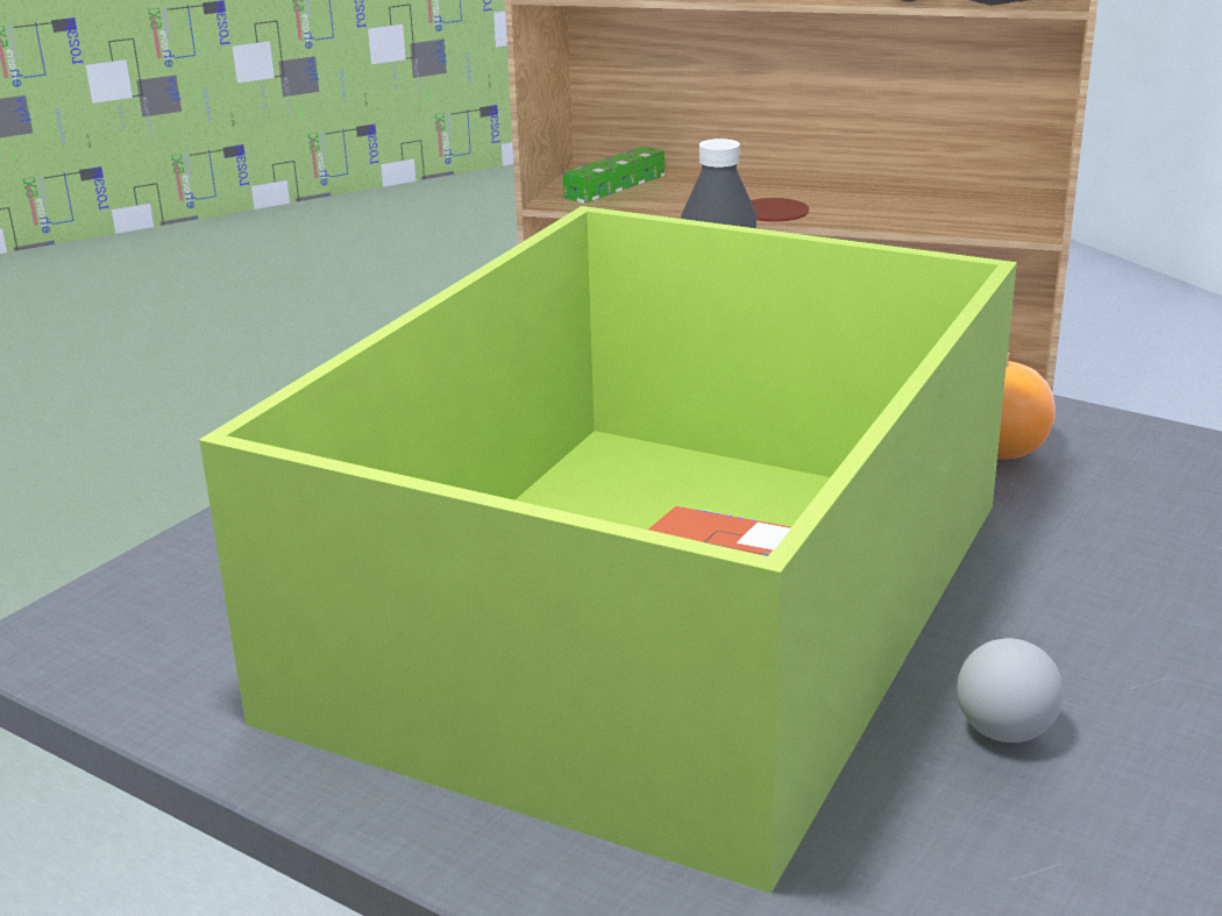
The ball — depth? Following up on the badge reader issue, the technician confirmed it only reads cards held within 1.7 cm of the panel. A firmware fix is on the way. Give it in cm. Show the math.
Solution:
Actual size ≈ 5.1 cm
Endpoints: (972, 653), (1047, 728)
Size in the image = √((1047 − 972)² + (728 − 653)²) = 106 px
Focal length ≈ 1530 px
Depth = focal length × actual size / size in the image = 1530 × 5.1 / 106 = 73.6 cm
